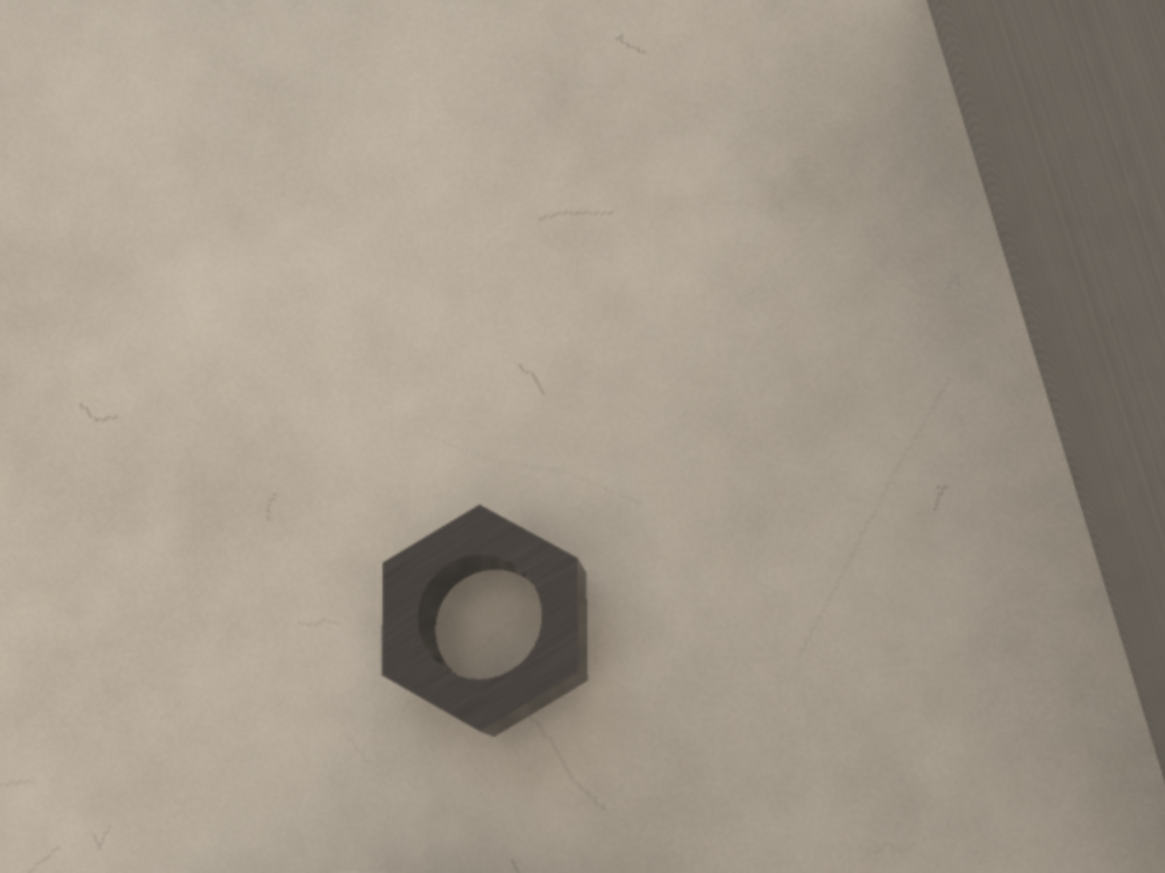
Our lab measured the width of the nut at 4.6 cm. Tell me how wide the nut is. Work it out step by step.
Real size = 4.6 cm (your figure)
No estimate is needed, so the answer is 4.6 cm.
